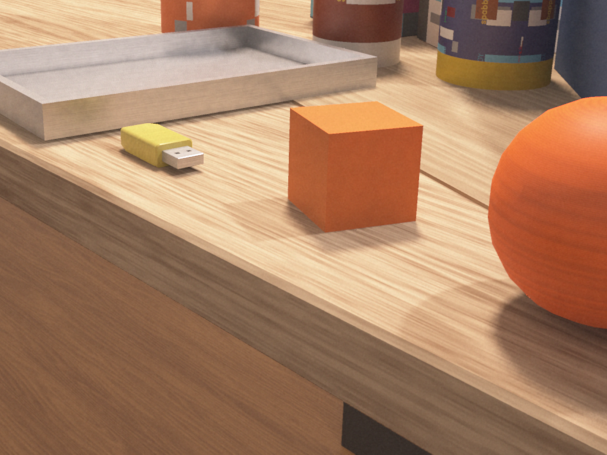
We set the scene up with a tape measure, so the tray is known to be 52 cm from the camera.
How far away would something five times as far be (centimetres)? 260
